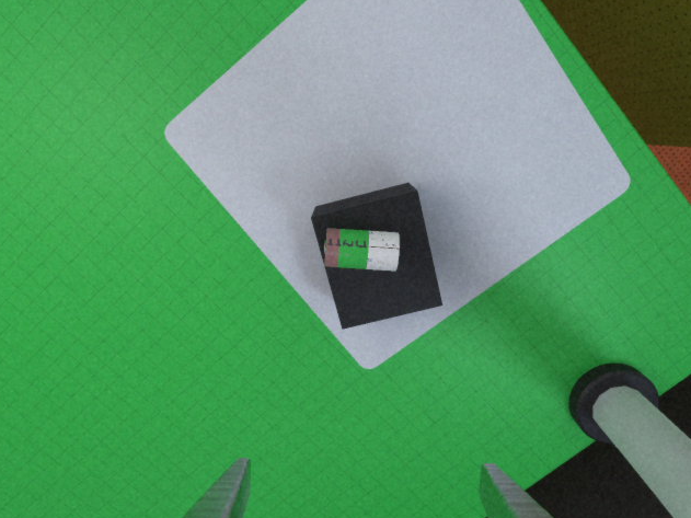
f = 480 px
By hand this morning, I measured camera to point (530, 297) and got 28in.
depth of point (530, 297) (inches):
28
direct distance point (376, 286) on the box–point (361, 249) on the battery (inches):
3
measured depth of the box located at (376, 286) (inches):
24
